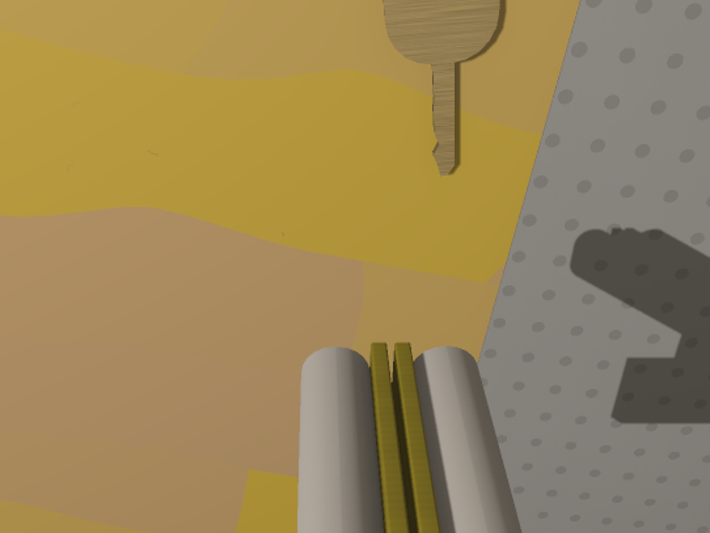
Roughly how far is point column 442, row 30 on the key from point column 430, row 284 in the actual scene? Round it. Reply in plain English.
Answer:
Going straight from point column 442, row 30 on the key to point column 430, row 284 covers 3 inches.
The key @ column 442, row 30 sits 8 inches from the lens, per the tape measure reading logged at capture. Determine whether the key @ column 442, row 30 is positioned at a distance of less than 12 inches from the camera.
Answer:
yep
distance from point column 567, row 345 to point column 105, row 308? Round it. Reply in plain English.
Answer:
In the real scene, point column 567, row 345 and point column 105, row 308 are separated by 6 inches, point to point.
